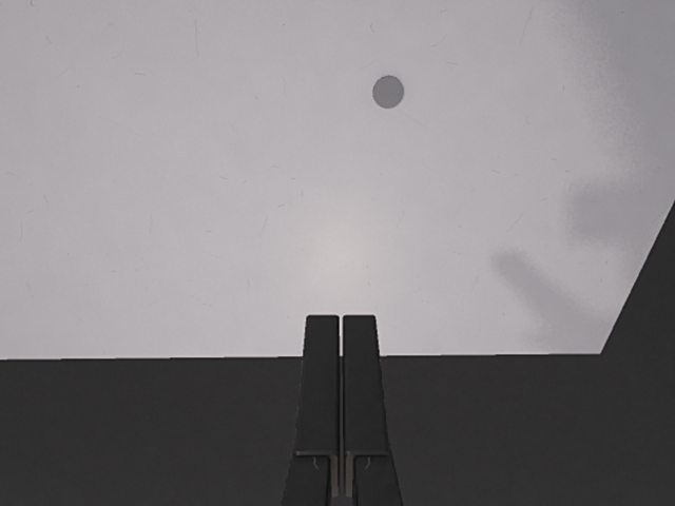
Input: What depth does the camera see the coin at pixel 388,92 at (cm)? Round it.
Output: Roughly 29 cm
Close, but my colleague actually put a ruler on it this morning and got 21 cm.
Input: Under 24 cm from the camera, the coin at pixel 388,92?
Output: Yes
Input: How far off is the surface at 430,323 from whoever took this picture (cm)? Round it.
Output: Roughly 30 cm
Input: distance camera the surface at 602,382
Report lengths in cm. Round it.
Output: Roughly 118 cm
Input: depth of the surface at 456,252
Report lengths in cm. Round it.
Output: Roughly 27 cm
